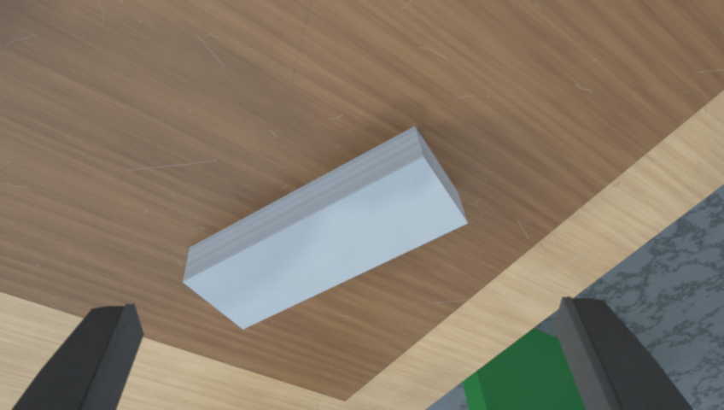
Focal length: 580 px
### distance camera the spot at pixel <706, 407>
about 185 cm

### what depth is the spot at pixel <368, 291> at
about 30 cm

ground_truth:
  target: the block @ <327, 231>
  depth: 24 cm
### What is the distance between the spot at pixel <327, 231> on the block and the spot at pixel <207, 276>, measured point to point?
about 6 cm

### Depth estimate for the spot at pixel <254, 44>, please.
about 21 cm

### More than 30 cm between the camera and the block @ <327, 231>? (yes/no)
no

